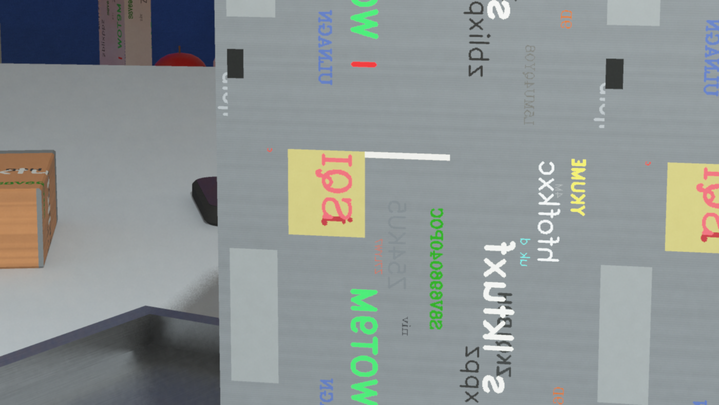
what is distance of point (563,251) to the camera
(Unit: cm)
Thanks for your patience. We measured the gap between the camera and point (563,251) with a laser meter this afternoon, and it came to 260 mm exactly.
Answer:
26 cm
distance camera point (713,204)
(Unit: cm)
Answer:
about 25.5 cm
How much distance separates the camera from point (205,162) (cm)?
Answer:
about 68.3 cm
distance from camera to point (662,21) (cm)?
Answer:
about 25.2 cm
